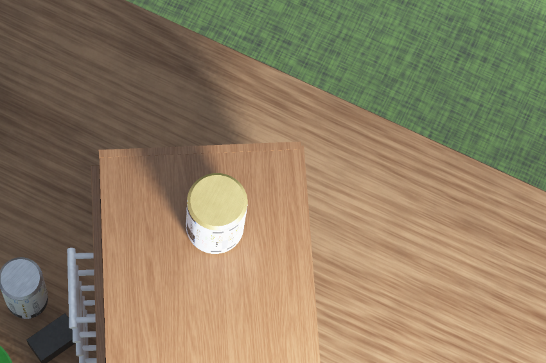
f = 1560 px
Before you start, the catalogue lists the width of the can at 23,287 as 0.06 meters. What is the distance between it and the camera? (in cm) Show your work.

Actual size ≈ 6.0 cm (given)
Edge pixels: (3, 295), (43, 280)
Size in pixels = √((43 − 3)² + (295 − 280)²) = 43 px
Depth = focal length × actual size ÷ size in pixels = 1560 × 6.0 ÷ 43 = 217.7 cm
